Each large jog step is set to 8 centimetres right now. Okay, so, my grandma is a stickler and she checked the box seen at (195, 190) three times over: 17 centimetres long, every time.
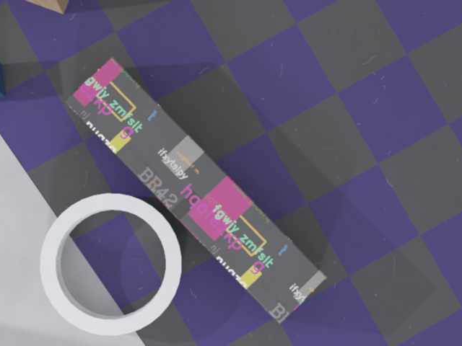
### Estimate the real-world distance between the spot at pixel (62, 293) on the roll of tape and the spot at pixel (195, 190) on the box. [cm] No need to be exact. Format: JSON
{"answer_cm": 9}

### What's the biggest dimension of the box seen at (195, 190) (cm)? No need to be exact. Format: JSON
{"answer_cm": 17}

